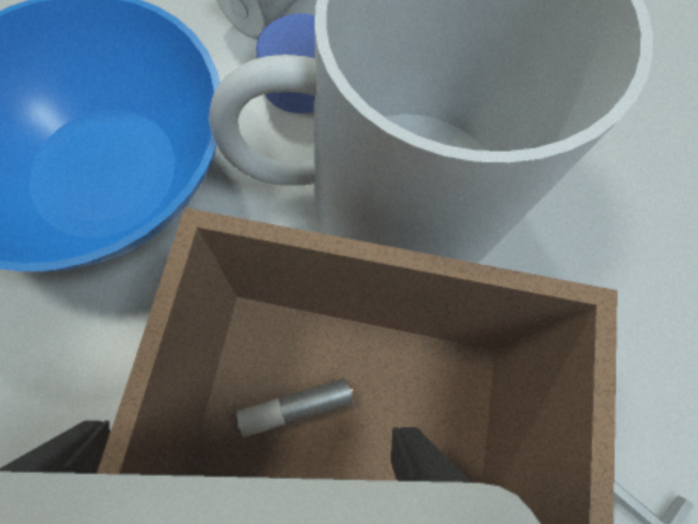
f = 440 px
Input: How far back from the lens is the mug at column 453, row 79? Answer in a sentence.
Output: The depth is 200 mm.
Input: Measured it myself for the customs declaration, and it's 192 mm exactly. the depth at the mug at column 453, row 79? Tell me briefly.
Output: Depth: 192 mm.
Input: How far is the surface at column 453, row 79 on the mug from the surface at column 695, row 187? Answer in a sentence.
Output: I get 119 mm.
